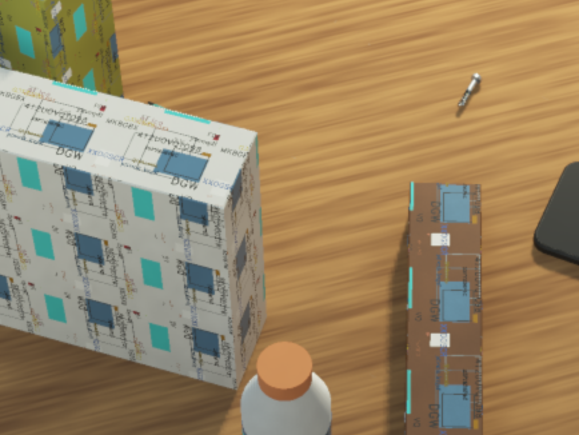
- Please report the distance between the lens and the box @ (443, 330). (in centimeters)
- 127.7 cm.
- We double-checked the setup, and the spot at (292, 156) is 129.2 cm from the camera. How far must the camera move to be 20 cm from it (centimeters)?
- 109.2 cm.
